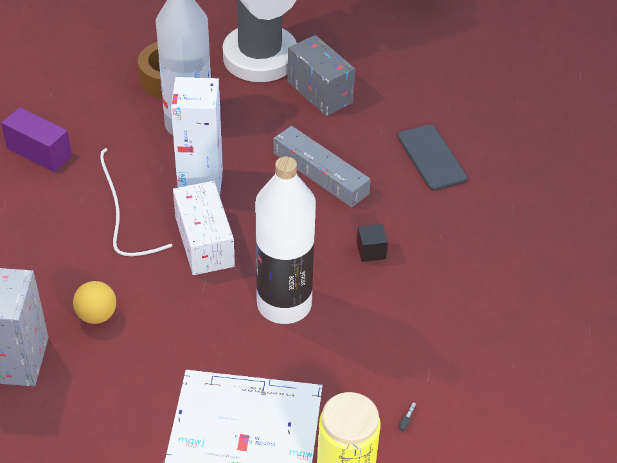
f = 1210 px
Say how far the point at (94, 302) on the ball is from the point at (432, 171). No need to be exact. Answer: around 65 cm
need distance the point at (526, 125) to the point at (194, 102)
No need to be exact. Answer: around 66 cm
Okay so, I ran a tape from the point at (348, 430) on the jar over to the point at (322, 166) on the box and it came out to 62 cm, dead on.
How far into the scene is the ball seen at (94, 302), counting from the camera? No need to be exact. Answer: around 185 cm
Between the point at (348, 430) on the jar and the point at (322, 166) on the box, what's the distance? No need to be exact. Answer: 62 cm
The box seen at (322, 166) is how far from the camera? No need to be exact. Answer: around 209 cm
